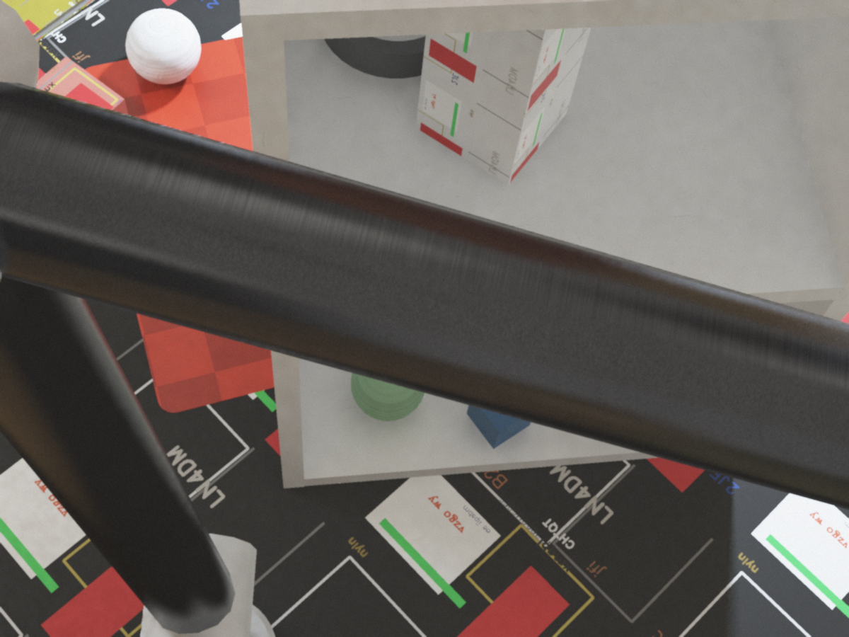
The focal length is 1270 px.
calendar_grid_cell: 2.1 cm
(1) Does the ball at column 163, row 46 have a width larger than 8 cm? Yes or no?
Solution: no
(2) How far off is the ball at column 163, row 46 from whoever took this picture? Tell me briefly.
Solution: The depth is 107.1 cm.
